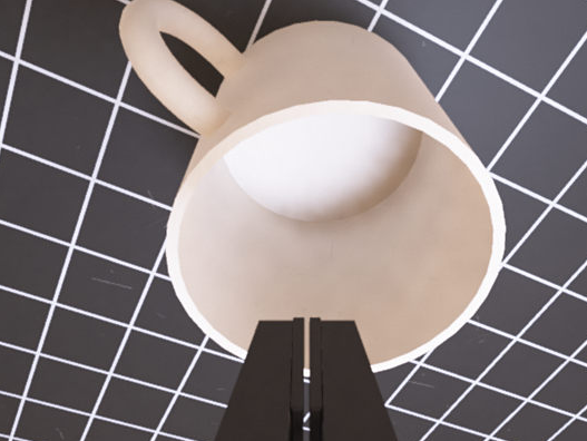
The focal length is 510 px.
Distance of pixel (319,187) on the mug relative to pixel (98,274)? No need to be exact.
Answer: about 12 centimetres
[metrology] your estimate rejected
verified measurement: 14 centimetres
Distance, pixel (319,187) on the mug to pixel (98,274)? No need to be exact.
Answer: 14 centimetres
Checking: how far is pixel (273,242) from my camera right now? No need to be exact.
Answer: about 25 centimetres
